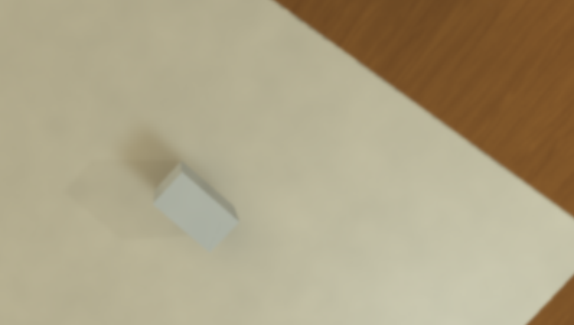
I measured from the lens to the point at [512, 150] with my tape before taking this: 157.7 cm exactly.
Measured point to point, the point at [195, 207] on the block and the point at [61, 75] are 18.9 cm apart.
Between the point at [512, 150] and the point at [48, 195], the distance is 136 cm.
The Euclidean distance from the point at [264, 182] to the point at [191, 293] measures 14.8 cm.
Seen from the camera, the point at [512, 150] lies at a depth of 157.7 cm.
